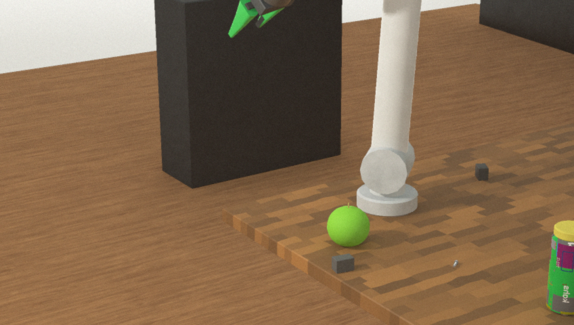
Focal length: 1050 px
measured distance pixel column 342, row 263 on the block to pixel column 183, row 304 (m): 1.57
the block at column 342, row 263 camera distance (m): 1.89
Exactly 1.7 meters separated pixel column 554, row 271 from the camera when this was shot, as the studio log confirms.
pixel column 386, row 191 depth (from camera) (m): 2.11
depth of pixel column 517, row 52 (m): 6.54
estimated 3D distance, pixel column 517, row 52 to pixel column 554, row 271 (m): 5.02
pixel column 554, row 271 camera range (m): 1.7
